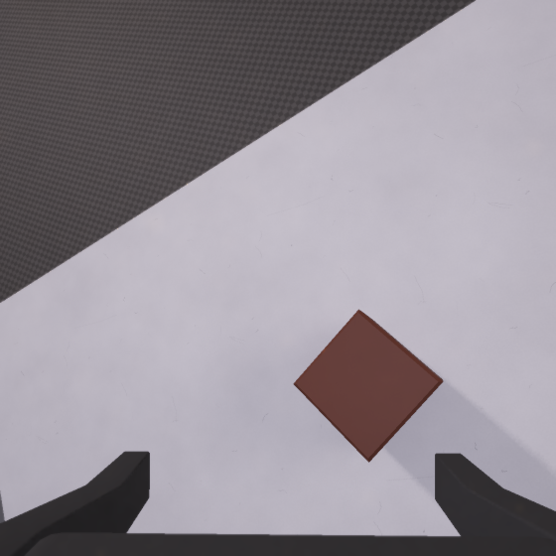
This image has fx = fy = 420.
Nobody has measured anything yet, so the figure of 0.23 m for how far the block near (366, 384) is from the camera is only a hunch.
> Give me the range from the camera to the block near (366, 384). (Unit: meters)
Looks like 0.184 m.
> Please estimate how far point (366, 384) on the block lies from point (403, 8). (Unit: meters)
Somewhere around 1.145 m.
